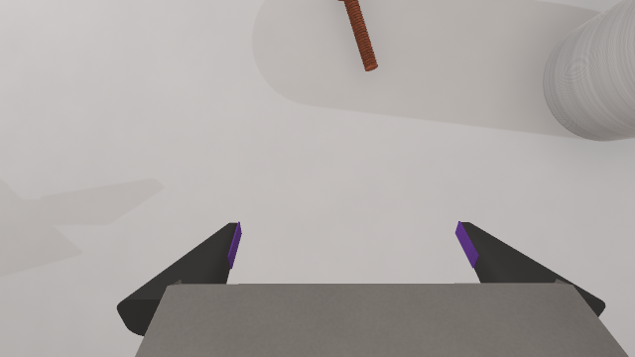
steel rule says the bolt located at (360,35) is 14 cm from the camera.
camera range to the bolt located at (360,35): 14 cm
